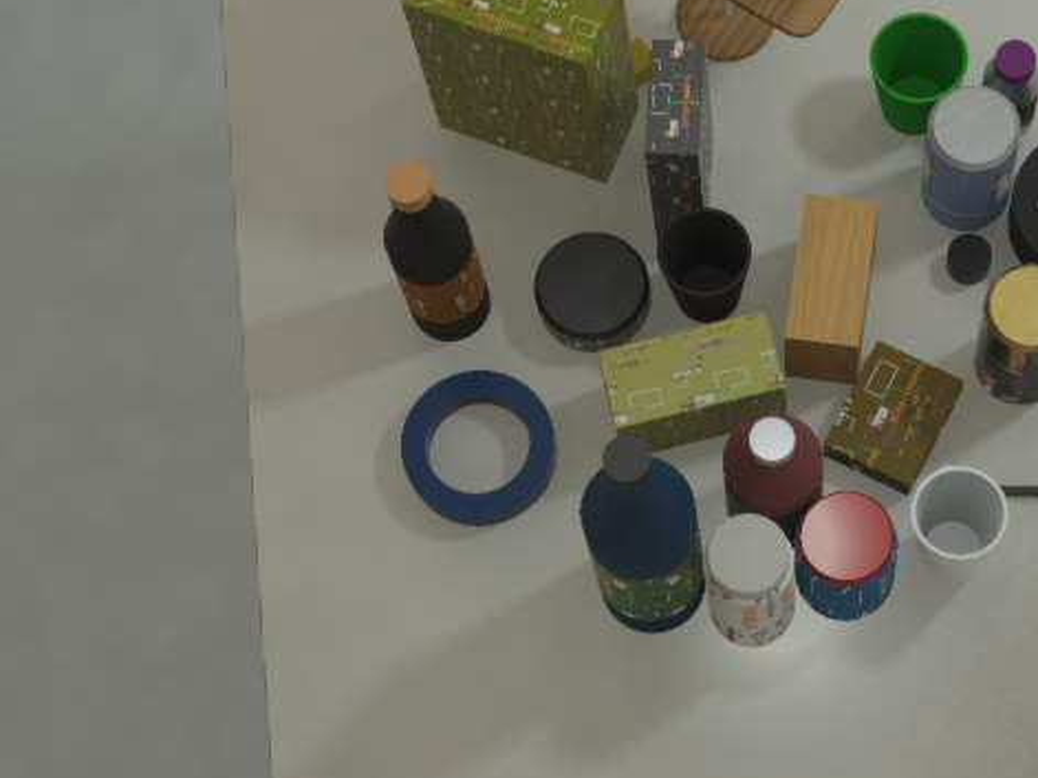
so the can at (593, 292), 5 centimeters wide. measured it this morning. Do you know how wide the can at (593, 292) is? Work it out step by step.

Physical size: about 5.0 cm (your figure)
Answer: 5.0 cm
